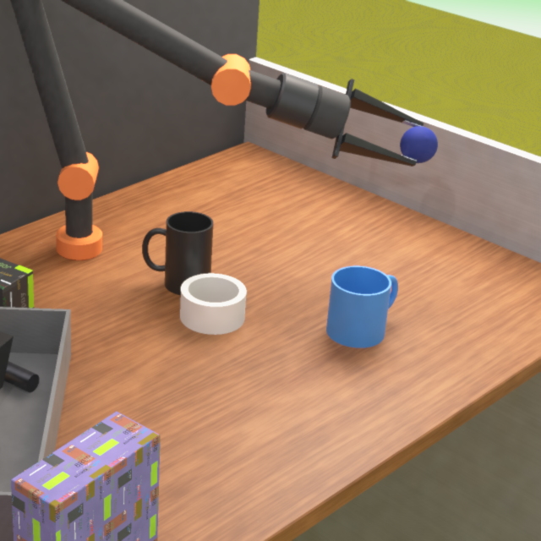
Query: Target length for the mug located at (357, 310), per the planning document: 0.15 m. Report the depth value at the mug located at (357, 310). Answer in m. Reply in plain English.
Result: The mug located at (357, 310) sits 1.72 m from the camera.
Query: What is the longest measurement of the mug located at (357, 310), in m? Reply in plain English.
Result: Along its longest axis, the mug located at (357, 310) measures 0.12 m.
